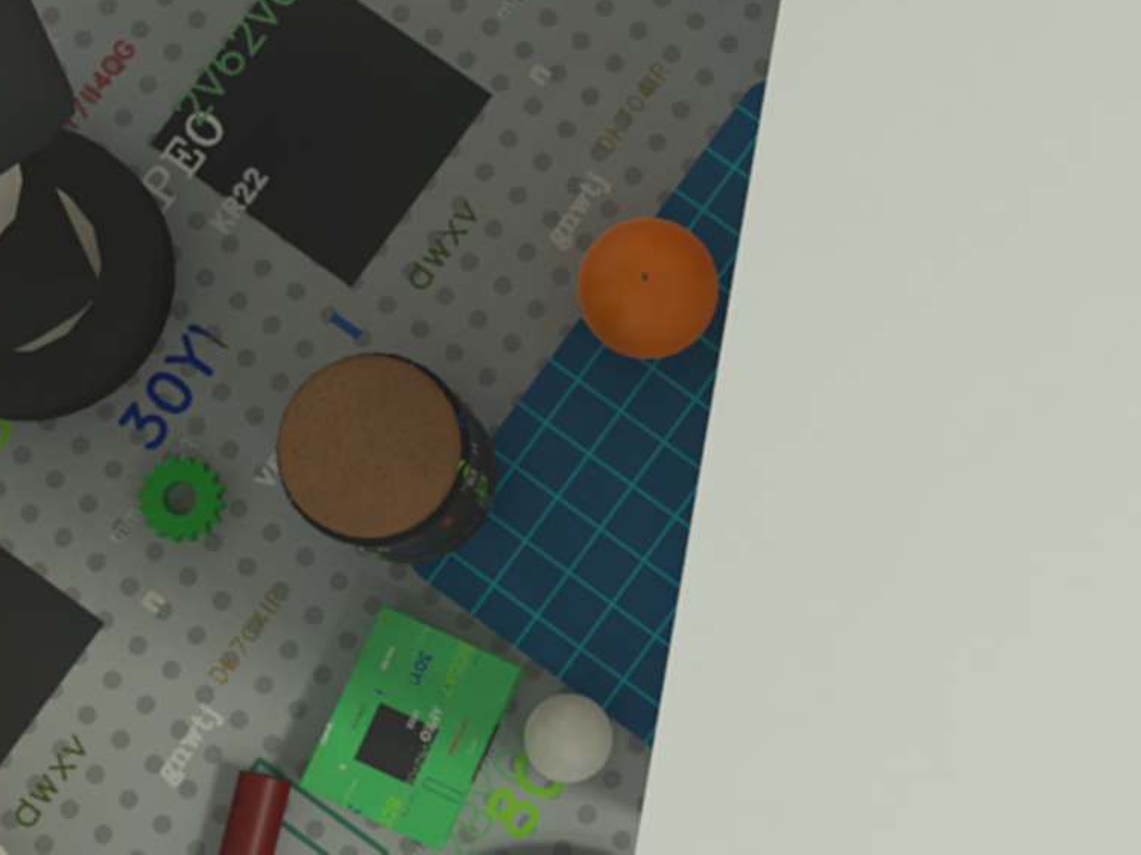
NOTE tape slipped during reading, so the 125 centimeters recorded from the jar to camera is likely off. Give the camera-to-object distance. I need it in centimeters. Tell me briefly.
119 centimeters or so.
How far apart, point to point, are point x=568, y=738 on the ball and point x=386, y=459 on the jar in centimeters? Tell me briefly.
roughly 17 centimeters
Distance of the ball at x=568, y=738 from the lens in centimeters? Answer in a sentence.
It's about 128 centimeters away.
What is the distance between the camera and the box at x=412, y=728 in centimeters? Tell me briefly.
Approximately 130 centimeters.
